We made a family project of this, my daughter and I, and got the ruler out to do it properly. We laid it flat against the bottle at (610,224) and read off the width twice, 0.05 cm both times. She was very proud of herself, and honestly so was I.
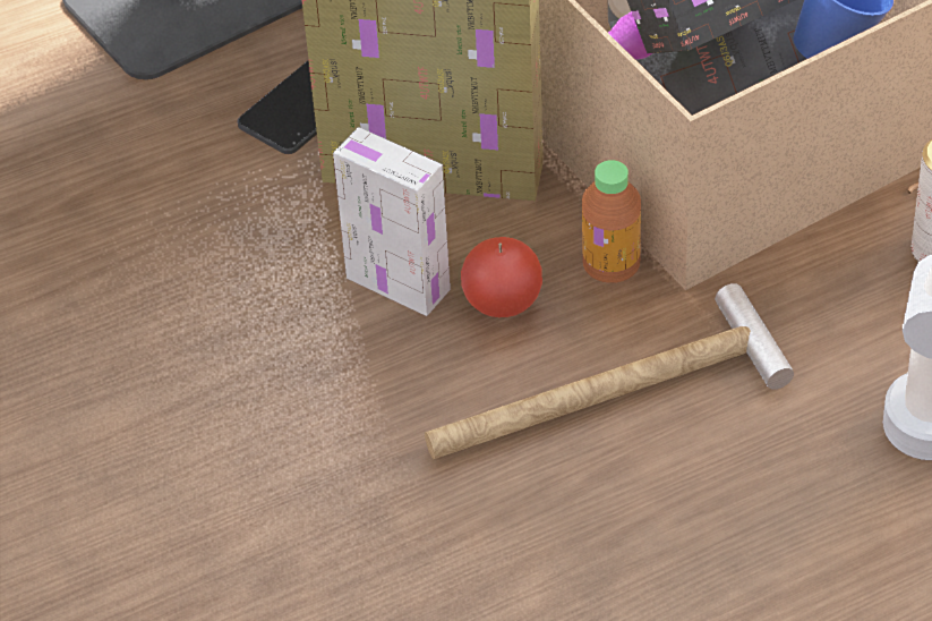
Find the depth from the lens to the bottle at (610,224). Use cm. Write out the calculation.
0.05 cm can't be right, so I'll go by the picture.
True span ≈ 5.3 cm
Edges: (582, 221), (640, 221)
Span in pixels = 640 - 582 = 58 px
Focal length ≈ 2600 px
Distance = focal length × true span / span in pixels = 2600 × 5.3 / 58 = 237.6 cm
